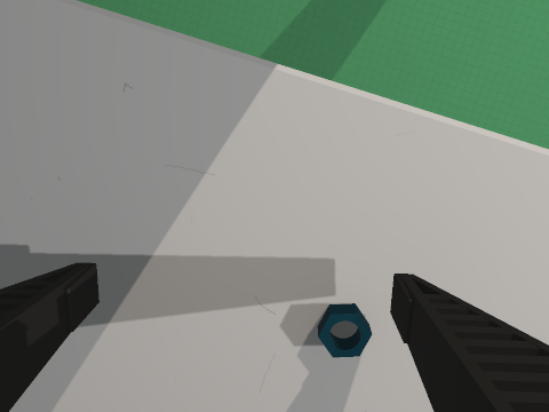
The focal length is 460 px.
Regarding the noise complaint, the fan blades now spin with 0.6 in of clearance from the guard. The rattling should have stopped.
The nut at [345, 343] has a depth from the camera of 6.4 in.
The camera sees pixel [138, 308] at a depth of 6.7 in.
